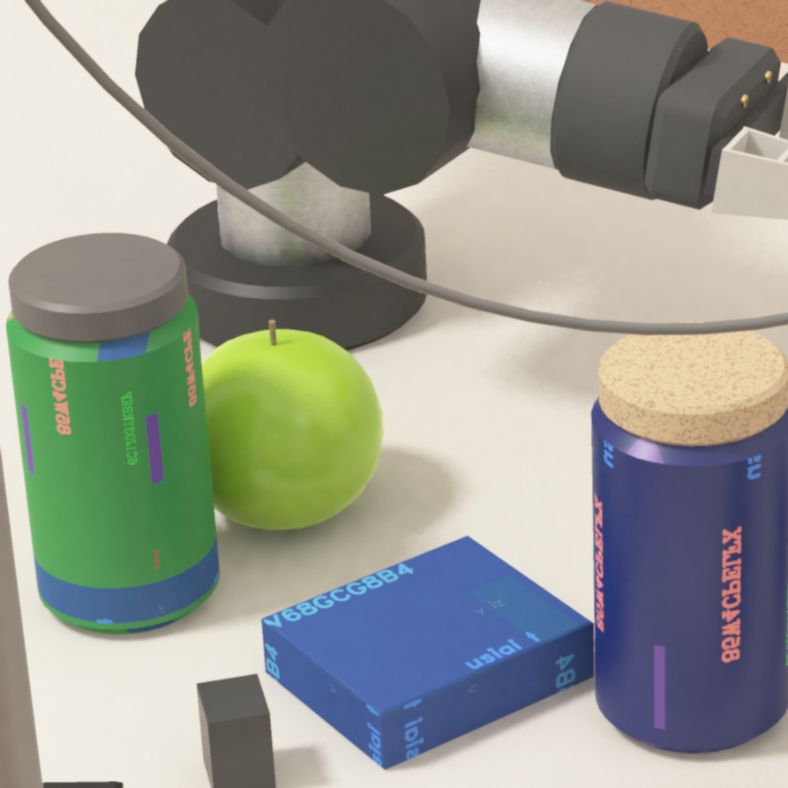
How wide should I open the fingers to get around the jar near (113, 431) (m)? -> 0.069 m.
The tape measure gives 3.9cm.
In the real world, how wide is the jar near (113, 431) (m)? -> 0.039 m.
